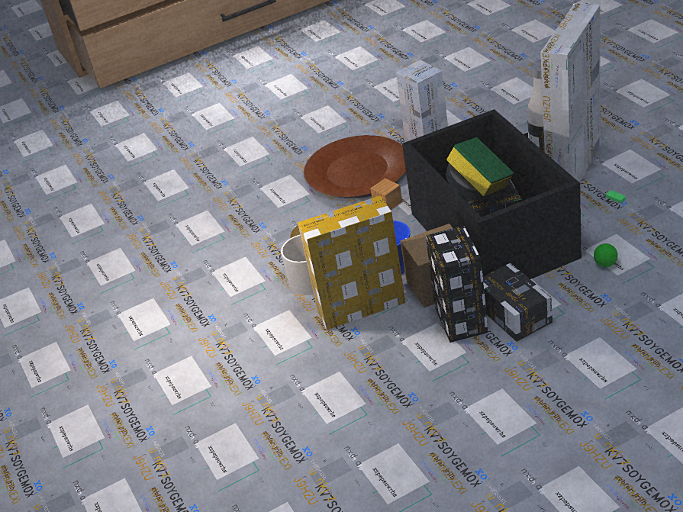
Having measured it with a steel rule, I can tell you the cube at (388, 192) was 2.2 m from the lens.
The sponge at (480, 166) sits 2 m from the camera.
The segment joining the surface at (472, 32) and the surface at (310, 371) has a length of 1.22 m.
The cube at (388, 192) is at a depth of 2.2 m.
